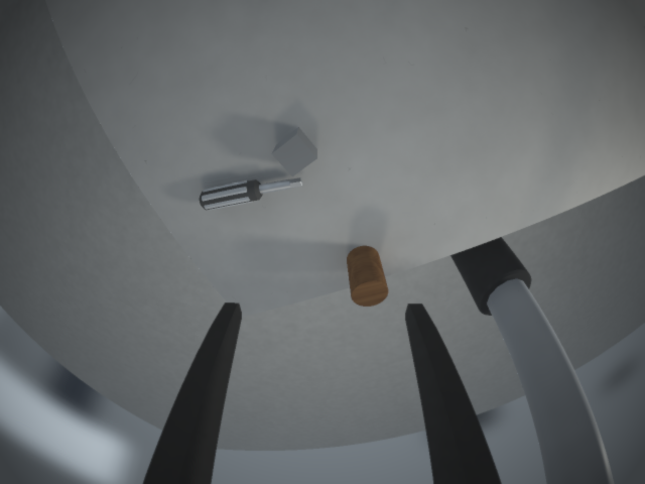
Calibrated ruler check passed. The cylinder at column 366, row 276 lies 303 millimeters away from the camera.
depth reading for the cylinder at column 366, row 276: 303 millimeters
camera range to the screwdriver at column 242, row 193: 280 millimeters
